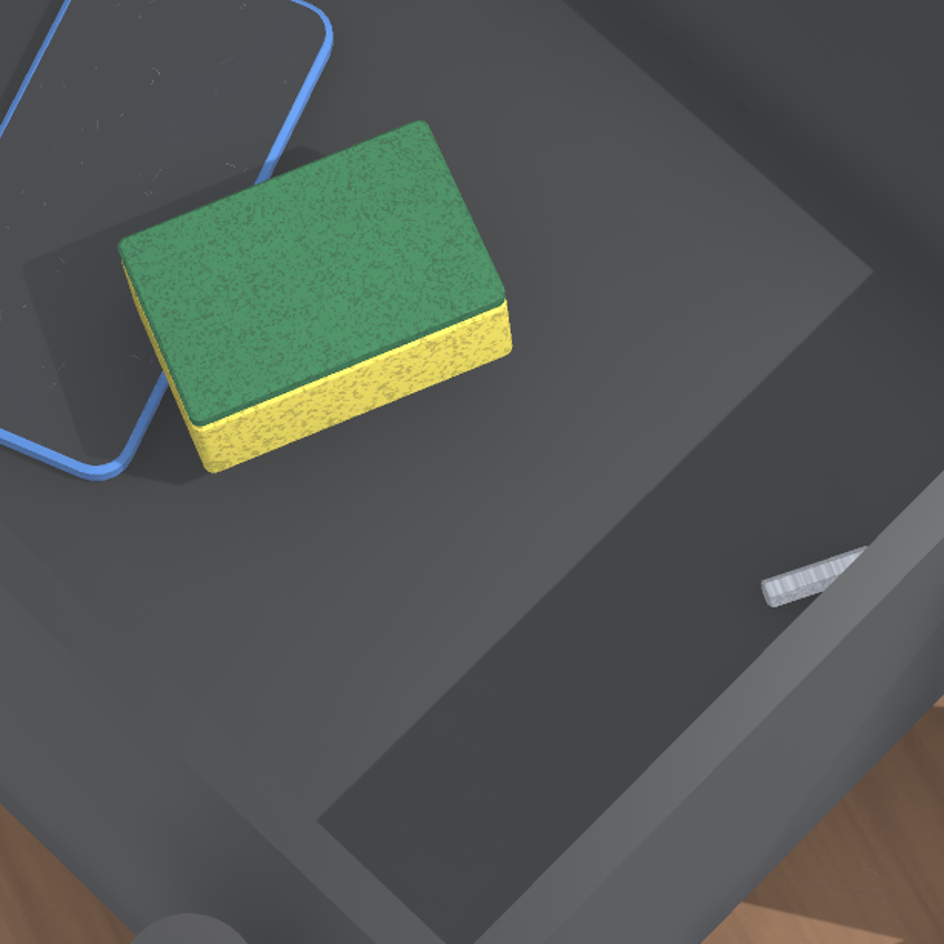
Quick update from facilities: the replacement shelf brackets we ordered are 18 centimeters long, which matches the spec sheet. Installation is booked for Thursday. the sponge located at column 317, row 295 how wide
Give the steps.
Distance ~ 121.6 cm
Opposite edges: (159, 359), (476, 230)
Size in pixels = sqrt((476 - 159)**2 + (359 - 230)**2) = 342 px
Focal length ~ 4580 px
True size = distance * size in pixels / focal length = 121.6 * 342 / 4580 = 9.1 cm
